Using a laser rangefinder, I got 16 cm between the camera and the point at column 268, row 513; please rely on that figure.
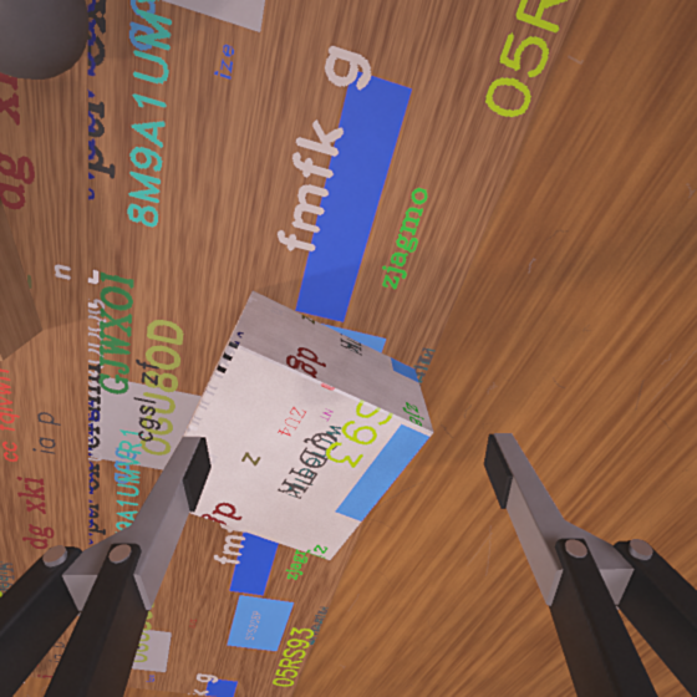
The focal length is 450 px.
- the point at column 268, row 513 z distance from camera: 16 cm
